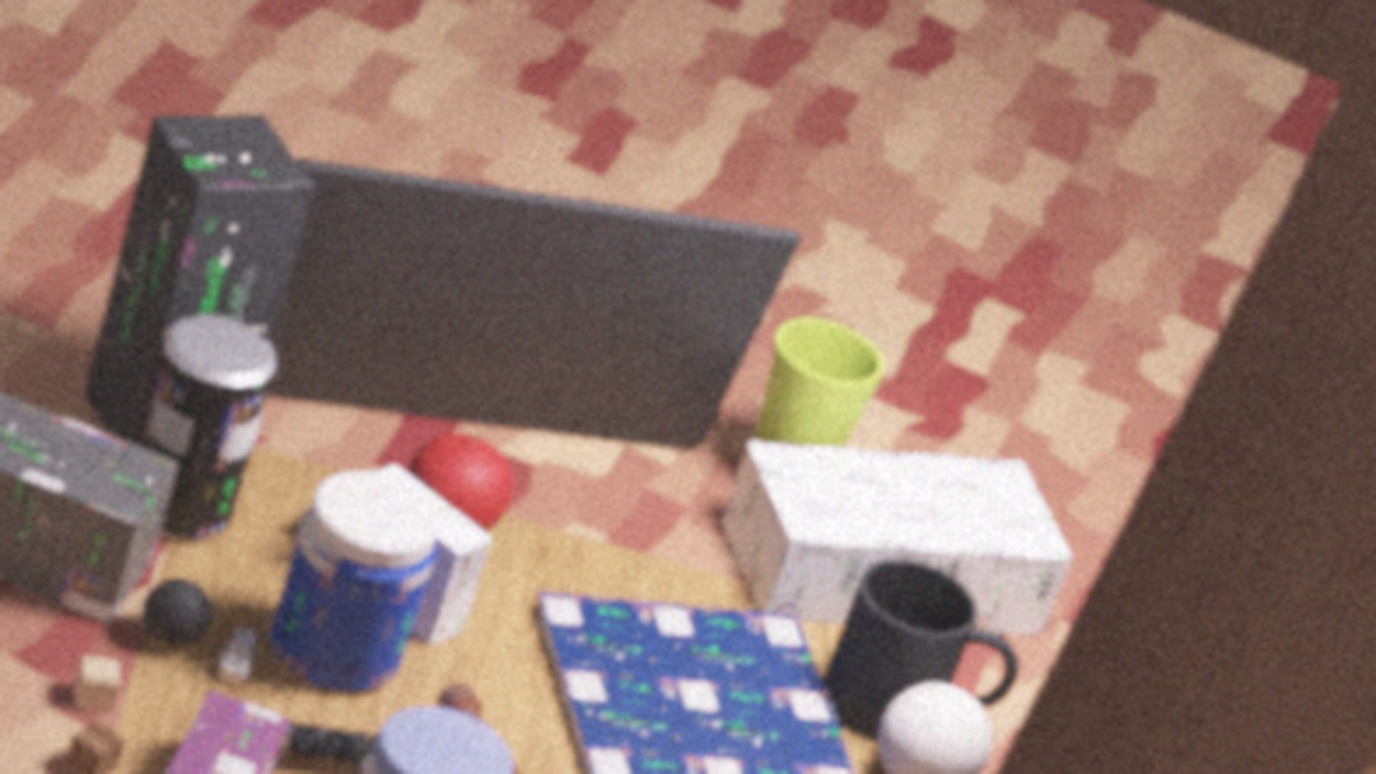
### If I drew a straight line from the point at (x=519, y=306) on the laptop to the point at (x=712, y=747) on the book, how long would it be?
About 0.32 metres, straight-line.

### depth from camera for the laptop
It's 2.86 metres away.

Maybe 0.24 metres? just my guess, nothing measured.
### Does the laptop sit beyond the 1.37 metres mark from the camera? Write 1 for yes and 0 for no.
1

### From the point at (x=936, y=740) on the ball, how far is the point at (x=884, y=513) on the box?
About 0.21 metres apart.

